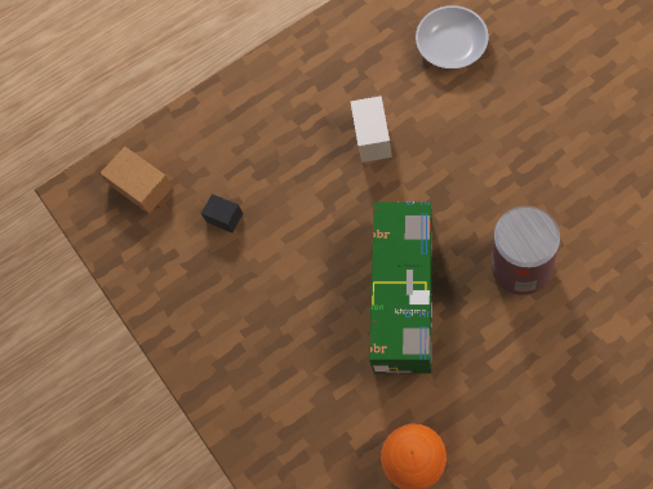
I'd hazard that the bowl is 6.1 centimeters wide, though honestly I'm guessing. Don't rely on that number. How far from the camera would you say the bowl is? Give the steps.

True size ≈ 9.5 cm
Opposite edges: (416, 36), (488, 36)
Apparent size = 488 - 416 = 72 px
Focal length ≈ 1010 px
Depth = focal length * true size / apparent size = 1010 * 9.5 / 72 = 133.3 cm
